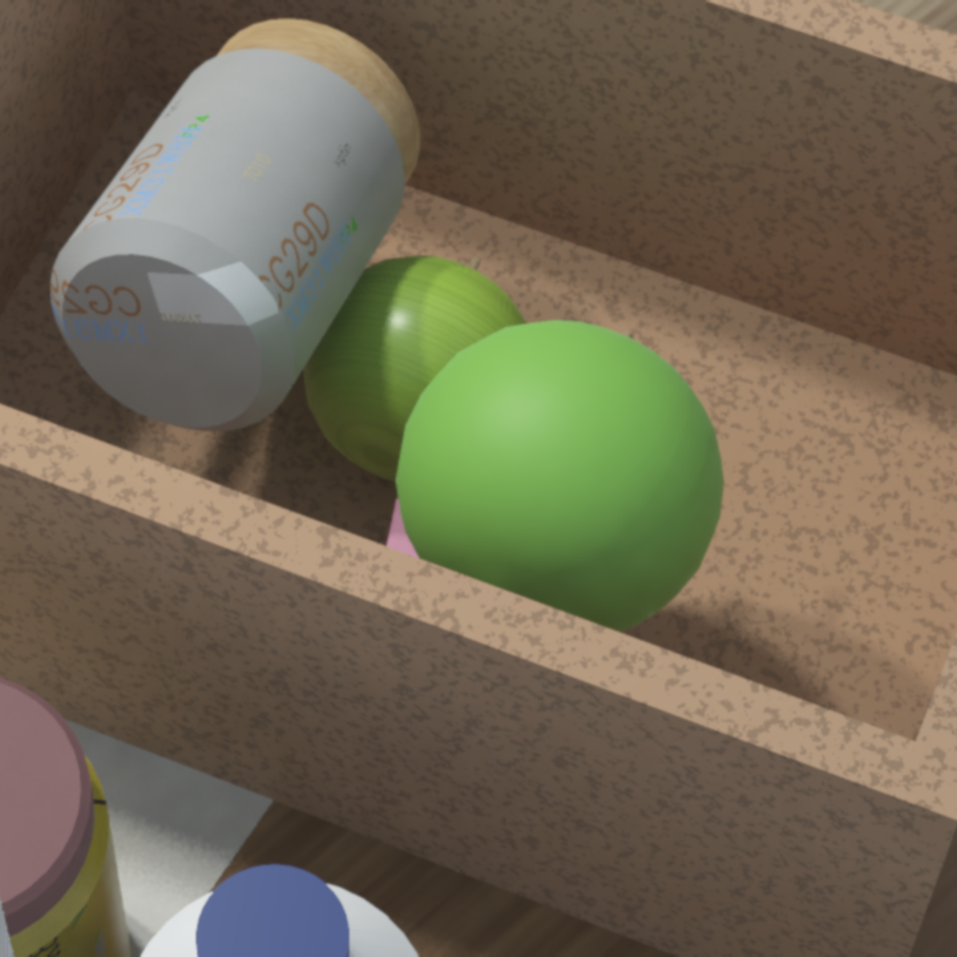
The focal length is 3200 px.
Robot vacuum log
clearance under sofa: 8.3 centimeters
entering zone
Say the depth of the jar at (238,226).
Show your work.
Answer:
Real size ≈ 11.1 cm
Edge pixels: (118, 399), (372, 51)
Apparent size = √((372 - 118)² + (399 - 51)²) = 431 px
Depth = focal length × real size / apparent size = 3200 × 11.1 / 431 = 82.4 cm
